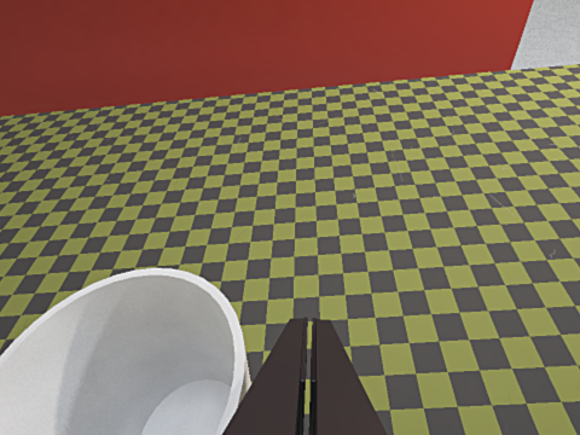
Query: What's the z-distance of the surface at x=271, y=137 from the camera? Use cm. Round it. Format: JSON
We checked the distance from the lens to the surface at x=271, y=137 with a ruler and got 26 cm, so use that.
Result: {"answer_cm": 26}
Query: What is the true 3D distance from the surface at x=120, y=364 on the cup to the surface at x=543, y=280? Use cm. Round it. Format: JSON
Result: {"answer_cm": 18}
